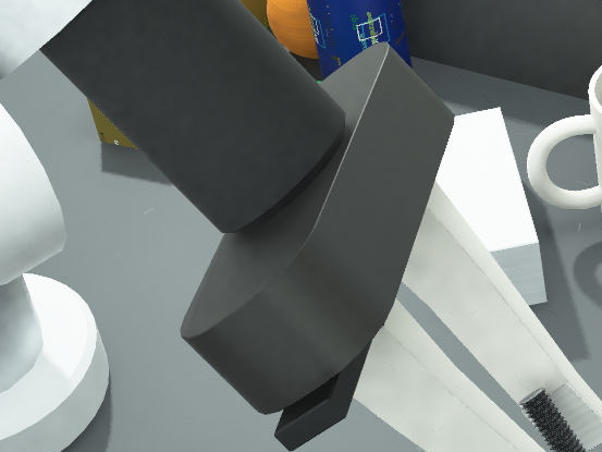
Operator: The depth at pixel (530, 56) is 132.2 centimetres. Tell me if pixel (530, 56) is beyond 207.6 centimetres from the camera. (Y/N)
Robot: N.
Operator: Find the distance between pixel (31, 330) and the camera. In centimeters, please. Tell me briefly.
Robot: 115.9 centimetres from the camera.
